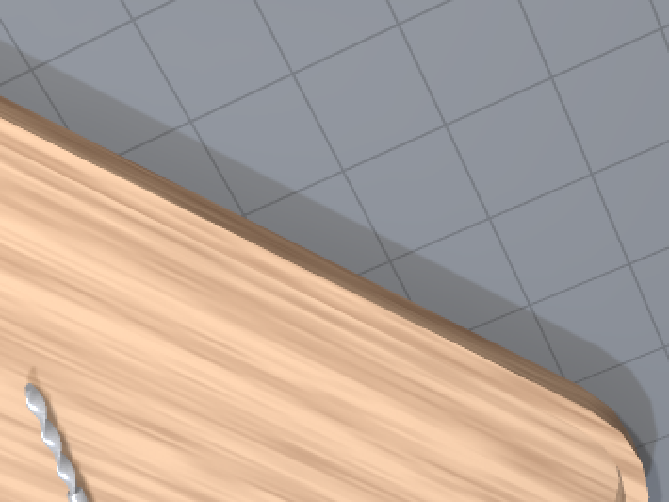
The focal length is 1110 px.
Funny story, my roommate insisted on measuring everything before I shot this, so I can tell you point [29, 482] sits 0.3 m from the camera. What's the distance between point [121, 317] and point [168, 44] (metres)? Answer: Approximately 0.071 m.
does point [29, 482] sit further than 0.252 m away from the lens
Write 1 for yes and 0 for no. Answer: 1
